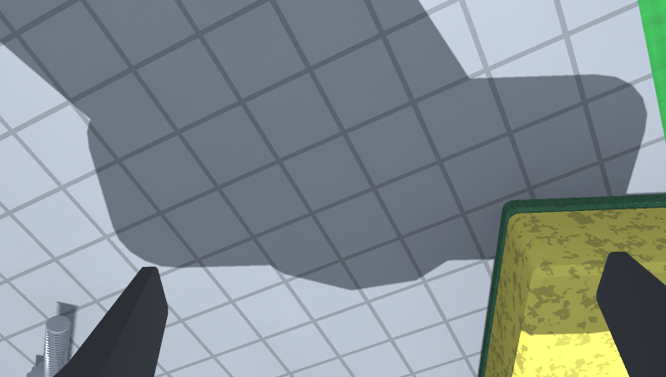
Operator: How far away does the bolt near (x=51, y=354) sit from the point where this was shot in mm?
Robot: 195
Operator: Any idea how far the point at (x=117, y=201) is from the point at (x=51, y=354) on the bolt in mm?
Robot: 64
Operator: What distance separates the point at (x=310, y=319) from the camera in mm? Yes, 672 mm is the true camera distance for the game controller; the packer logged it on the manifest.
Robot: 205
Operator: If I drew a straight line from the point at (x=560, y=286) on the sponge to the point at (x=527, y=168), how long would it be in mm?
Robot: 38
